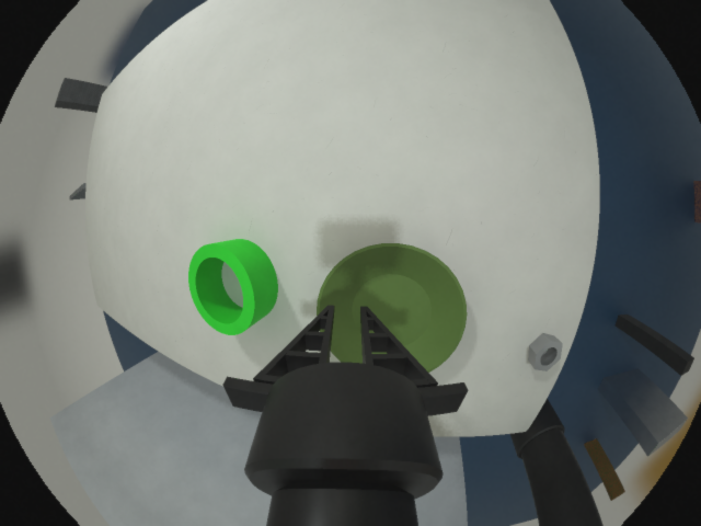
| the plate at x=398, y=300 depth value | 228 mm |
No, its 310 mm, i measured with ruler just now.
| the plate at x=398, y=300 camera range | 310 mm |
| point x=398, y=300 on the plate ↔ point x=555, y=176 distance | 298 mm |
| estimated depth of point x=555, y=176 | 227 mm |
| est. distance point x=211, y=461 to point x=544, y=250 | 1097 mm |
